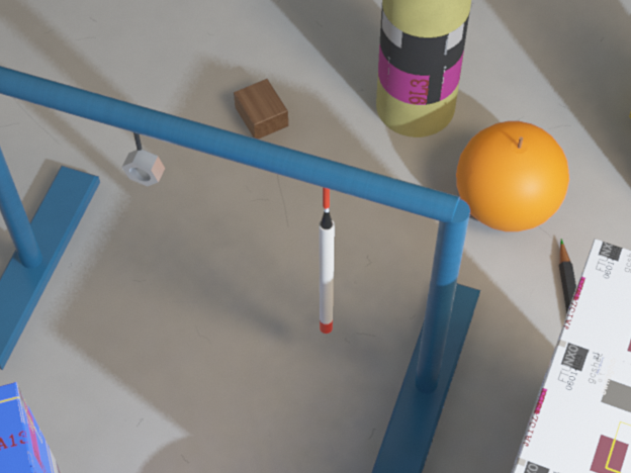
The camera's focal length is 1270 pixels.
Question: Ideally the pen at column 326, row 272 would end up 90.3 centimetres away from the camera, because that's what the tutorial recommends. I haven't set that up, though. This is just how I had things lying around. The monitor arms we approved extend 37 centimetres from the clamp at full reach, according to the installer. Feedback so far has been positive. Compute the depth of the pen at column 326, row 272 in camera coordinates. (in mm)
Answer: 745

